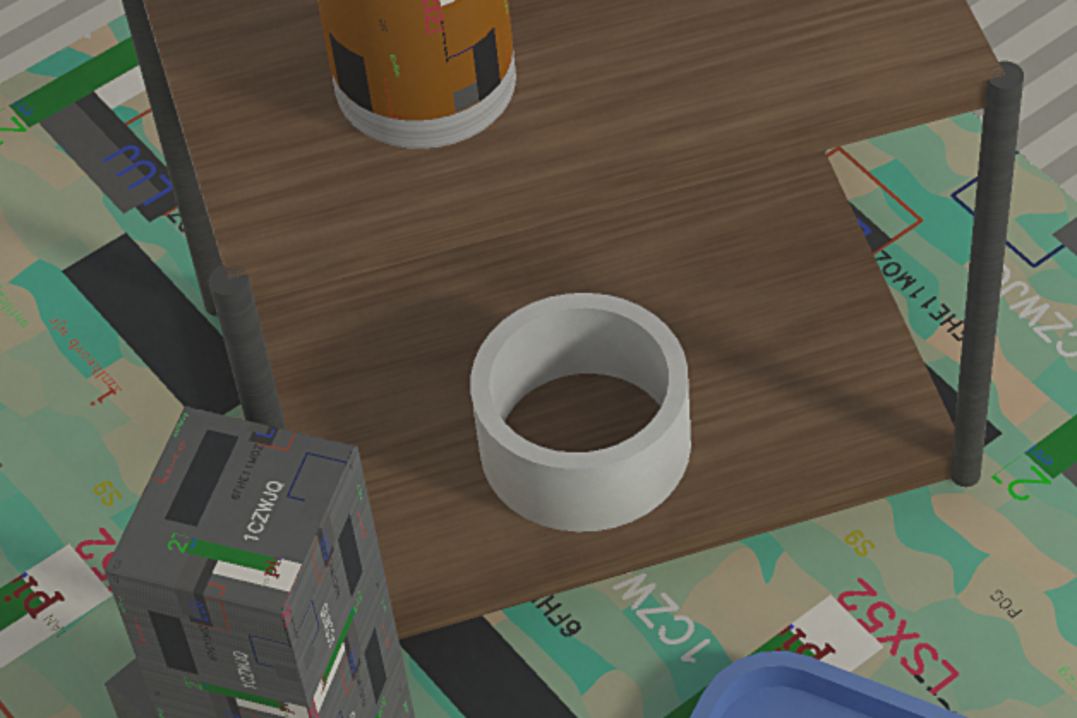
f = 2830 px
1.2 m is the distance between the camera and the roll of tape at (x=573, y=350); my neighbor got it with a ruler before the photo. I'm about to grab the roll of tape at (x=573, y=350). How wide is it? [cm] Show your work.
Depth ≈ 120.0 cm (your figure)
Edge pixels: (475, 416), (687, 407)
Size in pixels = √((687 - 475)² + (416 - 407)²) = 212 px
Actual size = depth × size in pixels / focal length = 120.0 × 212 / 2830 = 9.0 cm
